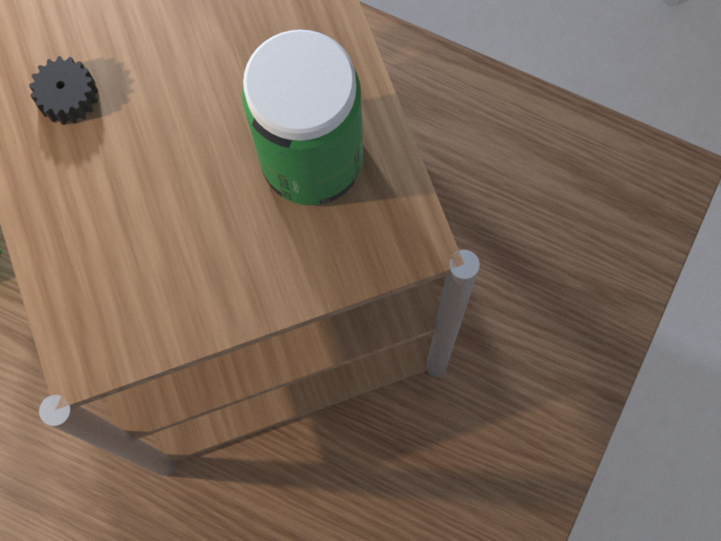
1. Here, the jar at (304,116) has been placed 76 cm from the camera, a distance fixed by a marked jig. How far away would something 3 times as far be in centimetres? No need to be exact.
228 cm
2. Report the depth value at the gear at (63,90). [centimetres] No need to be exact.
around 91 cm
